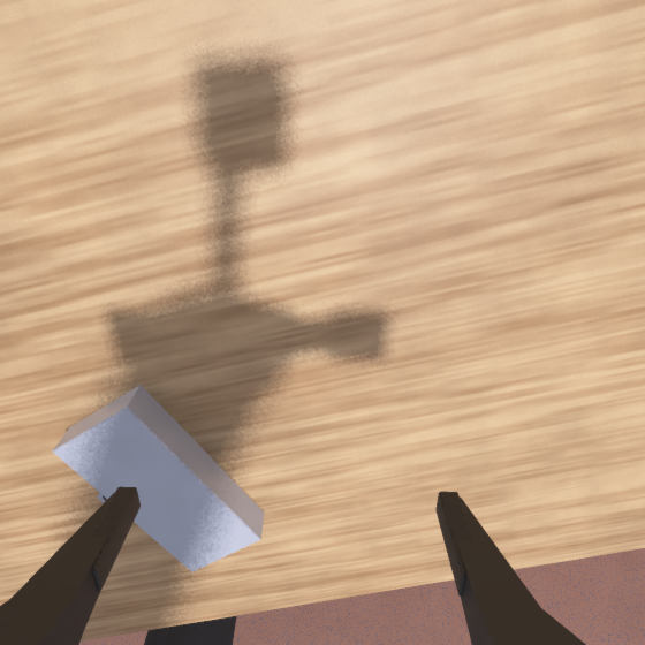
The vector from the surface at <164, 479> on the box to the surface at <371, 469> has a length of 13.5 centimetres.
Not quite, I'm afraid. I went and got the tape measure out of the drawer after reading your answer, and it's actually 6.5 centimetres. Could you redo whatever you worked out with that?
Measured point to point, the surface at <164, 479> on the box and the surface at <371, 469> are 6.5 centimetres apart.
